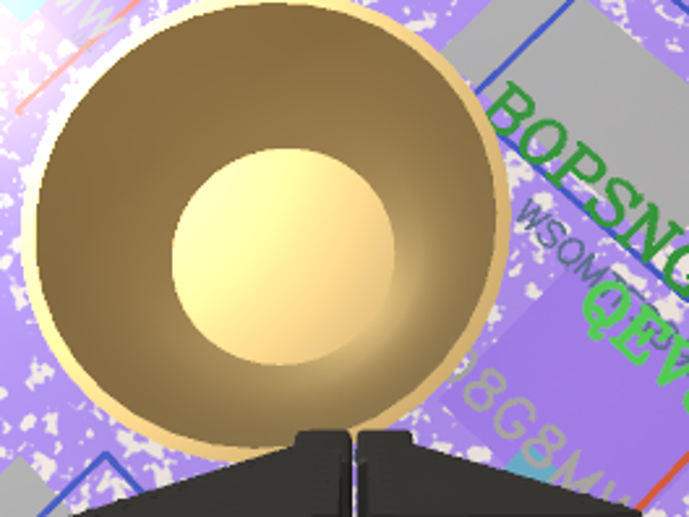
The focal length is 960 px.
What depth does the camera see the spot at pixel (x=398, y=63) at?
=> 214 mm
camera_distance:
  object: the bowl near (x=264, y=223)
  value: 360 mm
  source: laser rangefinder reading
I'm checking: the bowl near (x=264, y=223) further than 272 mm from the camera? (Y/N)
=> Y
